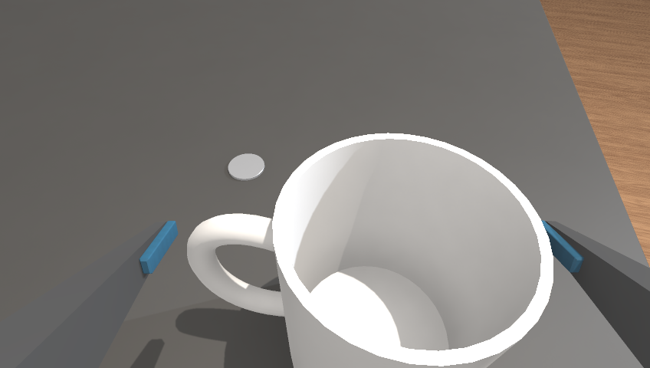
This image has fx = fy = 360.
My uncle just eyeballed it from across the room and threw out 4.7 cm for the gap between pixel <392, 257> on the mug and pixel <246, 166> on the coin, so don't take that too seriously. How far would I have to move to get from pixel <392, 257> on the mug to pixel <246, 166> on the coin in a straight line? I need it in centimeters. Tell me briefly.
11.6 cm or so.
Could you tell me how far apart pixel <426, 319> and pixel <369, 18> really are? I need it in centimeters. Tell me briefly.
It comes to 34.6 cm.
